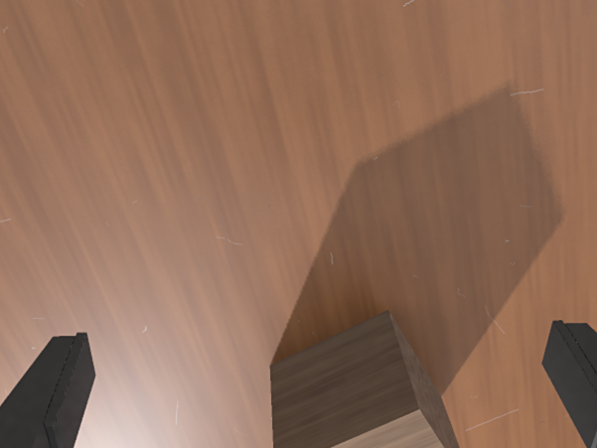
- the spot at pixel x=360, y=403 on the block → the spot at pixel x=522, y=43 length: 0.126 m
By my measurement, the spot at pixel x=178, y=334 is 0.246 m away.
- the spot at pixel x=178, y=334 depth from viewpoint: 0.246 m
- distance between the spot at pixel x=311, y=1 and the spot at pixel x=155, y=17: 0.046 m
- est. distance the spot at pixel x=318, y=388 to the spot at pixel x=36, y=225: 0.113 m
